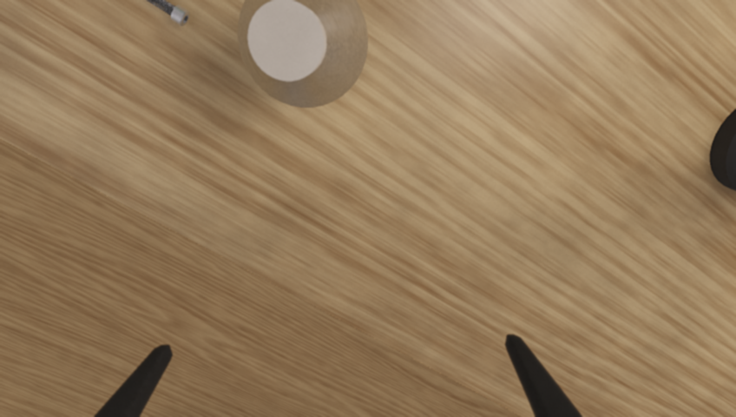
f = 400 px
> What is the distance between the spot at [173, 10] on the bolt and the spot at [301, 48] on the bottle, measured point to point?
18.8cm
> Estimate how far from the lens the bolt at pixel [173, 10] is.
28.7cm
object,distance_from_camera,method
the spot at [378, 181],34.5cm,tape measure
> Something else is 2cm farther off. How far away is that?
36.5cm
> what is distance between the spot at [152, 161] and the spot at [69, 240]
101.4cm
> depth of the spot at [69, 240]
110.6cm
